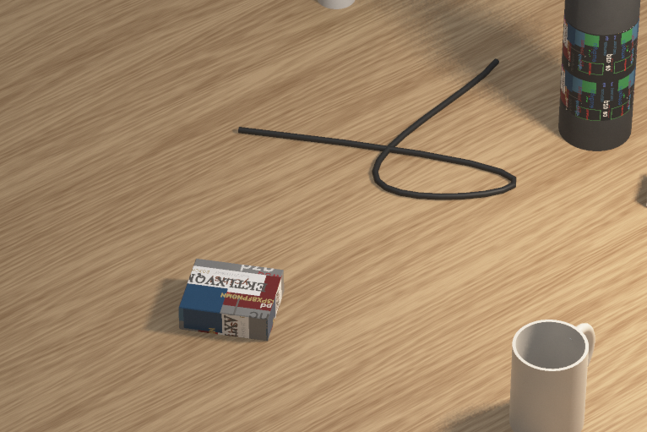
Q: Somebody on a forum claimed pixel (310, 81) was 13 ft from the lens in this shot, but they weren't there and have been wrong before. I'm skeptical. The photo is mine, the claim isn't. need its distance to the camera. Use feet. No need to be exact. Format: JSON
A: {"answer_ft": 12}
